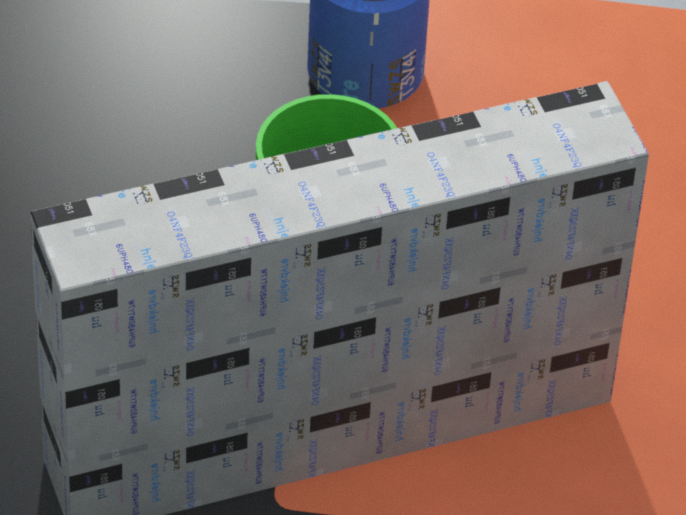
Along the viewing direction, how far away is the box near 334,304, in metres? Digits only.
1.58

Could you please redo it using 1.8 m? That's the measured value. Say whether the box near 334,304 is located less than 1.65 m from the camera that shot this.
no

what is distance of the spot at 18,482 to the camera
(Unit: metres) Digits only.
1.9

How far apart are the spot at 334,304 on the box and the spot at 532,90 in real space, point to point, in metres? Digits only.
0.39

